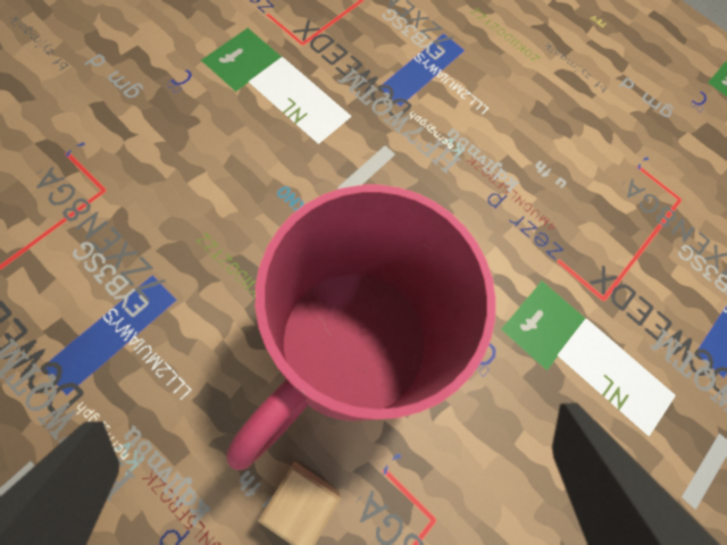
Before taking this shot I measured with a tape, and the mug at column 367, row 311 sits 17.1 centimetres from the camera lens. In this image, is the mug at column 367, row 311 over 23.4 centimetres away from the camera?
No
